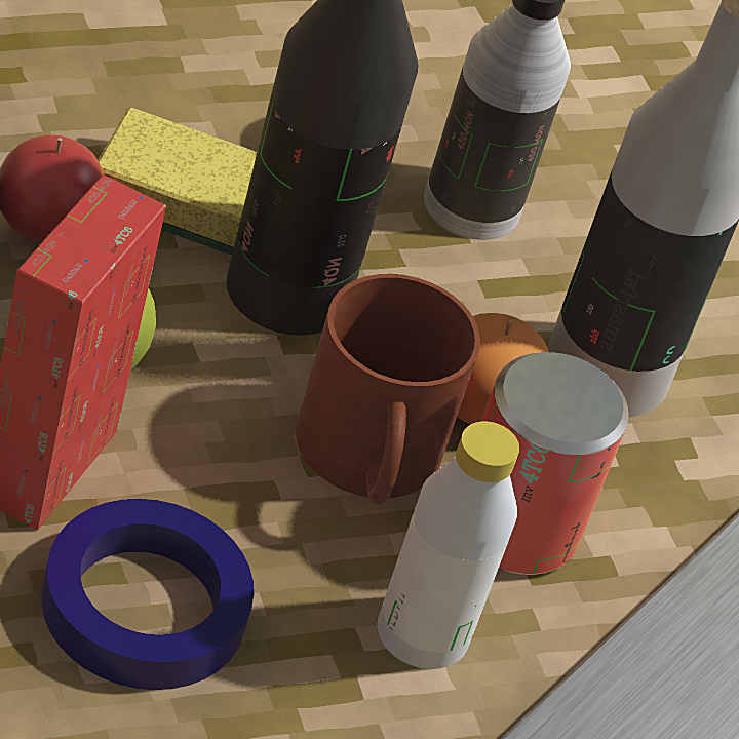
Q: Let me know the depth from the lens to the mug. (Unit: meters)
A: Looks like 1.62 m.
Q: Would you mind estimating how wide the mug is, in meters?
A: 0.08 m or so.
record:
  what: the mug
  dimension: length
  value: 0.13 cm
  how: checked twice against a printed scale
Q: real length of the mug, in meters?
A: Roughly 0.13 m. The 0.13 cm figure must have the wrong number or unit.
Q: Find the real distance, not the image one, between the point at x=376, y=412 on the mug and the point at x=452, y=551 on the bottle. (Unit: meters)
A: Just about 0.13 m.
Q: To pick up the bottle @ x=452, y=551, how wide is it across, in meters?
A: That'd be about 0.05 m.
